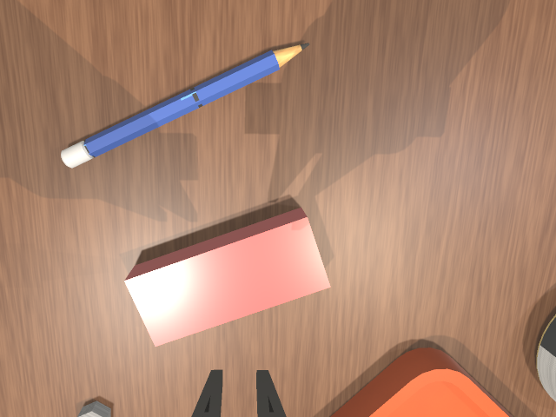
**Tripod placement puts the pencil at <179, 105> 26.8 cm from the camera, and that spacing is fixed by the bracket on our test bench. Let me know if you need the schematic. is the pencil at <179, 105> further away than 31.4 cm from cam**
nope

